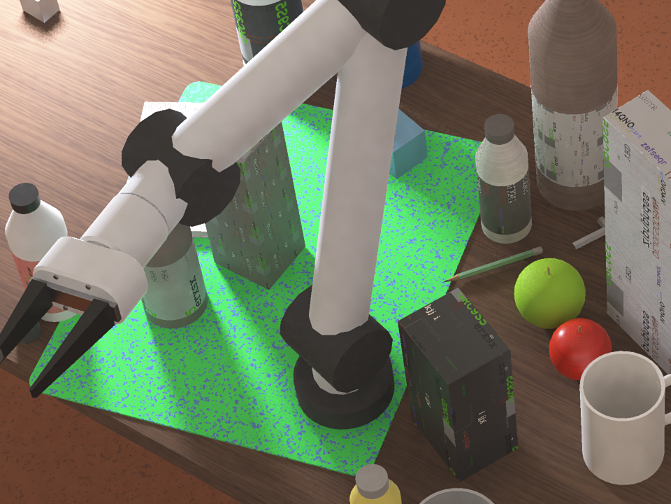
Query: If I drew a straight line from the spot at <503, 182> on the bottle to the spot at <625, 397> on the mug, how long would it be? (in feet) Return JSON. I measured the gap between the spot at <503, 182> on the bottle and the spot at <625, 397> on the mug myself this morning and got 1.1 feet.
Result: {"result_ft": 1.1}
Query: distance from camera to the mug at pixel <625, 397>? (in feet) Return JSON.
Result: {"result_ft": 9.4}
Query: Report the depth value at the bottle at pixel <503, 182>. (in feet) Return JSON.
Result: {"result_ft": 9.8}
